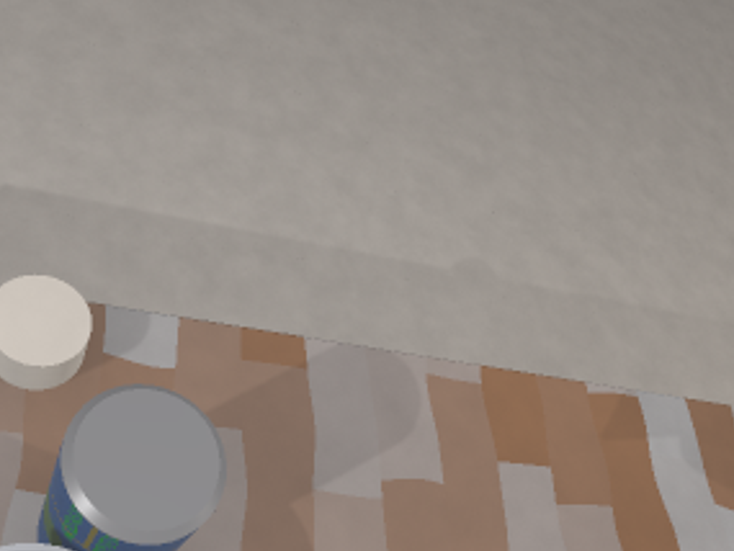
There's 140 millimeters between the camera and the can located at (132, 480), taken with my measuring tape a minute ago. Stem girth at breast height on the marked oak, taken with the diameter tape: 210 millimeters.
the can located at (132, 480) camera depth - 140 millimeters.
